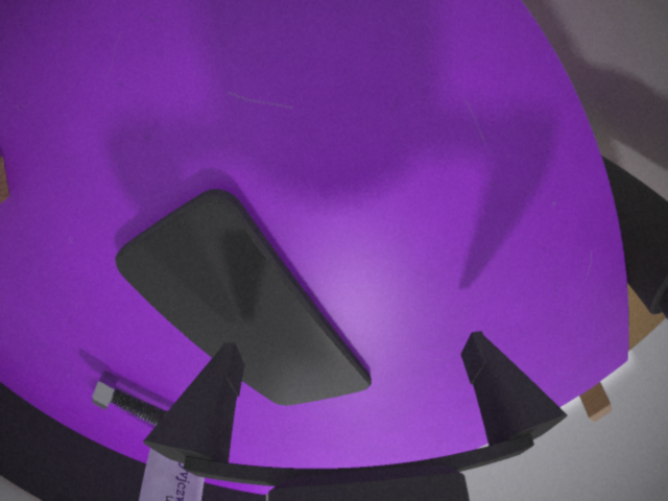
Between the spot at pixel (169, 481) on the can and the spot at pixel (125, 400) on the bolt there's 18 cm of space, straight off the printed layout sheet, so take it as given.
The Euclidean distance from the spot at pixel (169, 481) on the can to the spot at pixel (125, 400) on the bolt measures 18 cm.
